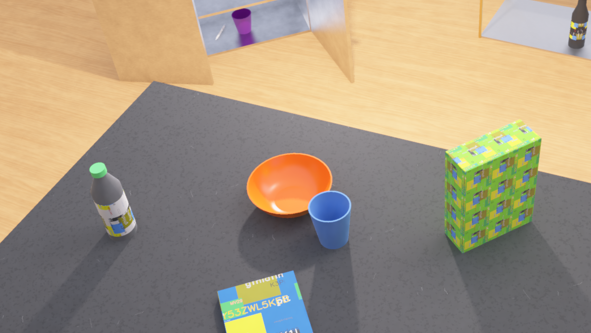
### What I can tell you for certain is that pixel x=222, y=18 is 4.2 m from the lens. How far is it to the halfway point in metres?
2.1 m.

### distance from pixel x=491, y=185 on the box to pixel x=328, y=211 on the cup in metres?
0.38 m.

